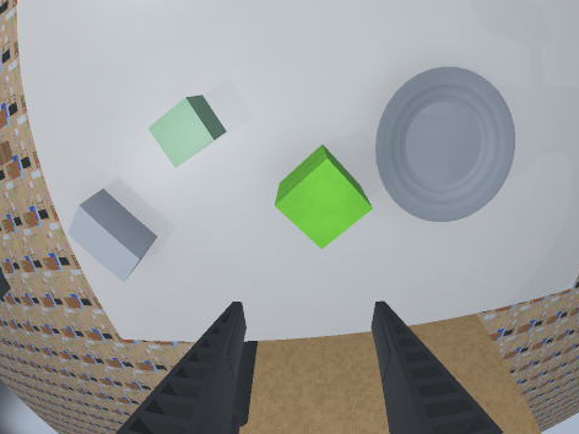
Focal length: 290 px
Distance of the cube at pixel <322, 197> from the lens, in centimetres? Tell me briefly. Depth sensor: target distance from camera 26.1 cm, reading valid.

Depth: 26.1 cm.

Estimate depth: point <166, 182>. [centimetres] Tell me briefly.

Depth: 32.7 cm.

